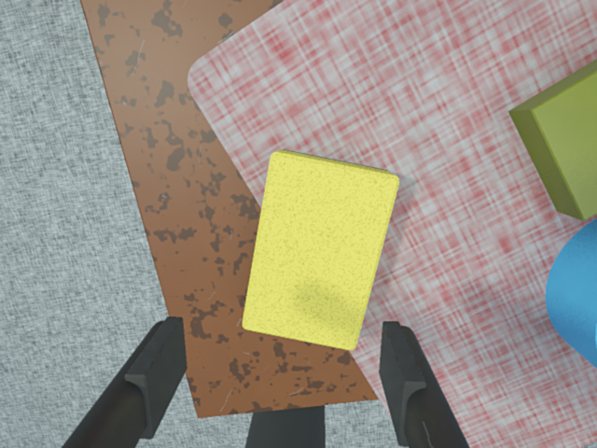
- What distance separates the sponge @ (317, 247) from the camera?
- 220 mm.
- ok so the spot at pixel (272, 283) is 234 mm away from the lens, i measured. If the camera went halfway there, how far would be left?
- 117 mm.
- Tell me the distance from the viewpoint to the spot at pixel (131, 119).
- 246 mm.
